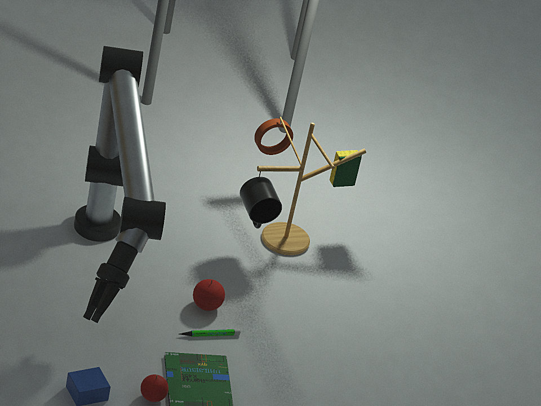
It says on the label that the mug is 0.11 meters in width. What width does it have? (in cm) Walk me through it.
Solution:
Physical size = 11.0 cm (given)
Answer: 11.0 cm
